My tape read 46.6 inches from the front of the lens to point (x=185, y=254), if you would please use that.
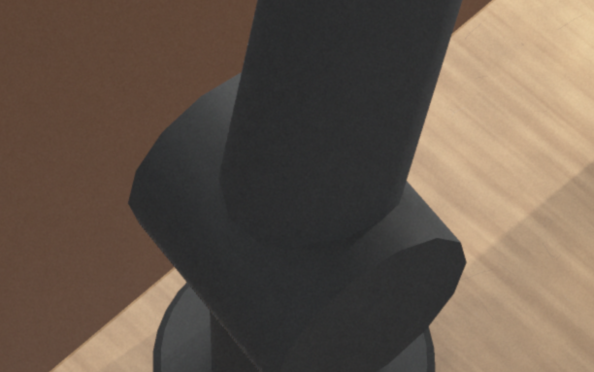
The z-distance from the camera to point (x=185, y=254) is 46.6 inches.
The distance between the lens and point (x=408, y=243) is 45.1 inches.
